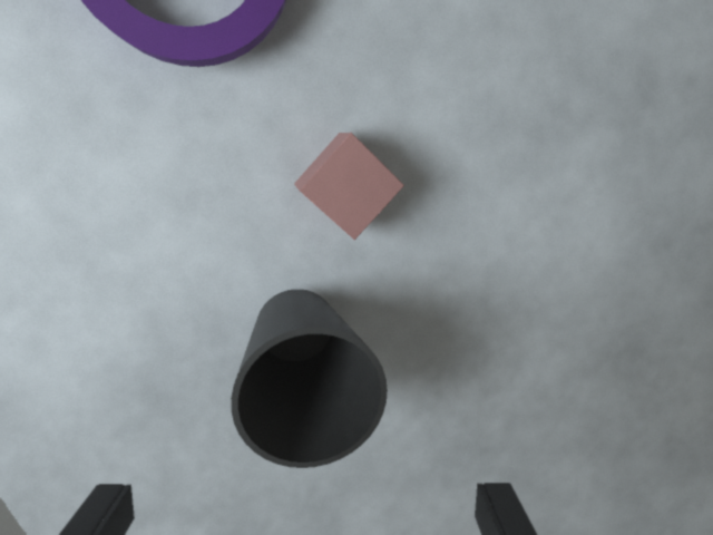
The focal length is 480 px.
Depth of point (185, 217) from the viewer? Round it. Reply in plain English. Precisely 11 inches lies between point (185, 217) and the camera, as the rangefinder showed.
Seen from the camera, point (185, 217) lies at a depth of 11 inches.
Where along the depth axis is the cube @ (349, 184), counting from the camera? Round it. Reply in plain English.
The range from the camera to the cube @ (349, 184) is 10 inches.
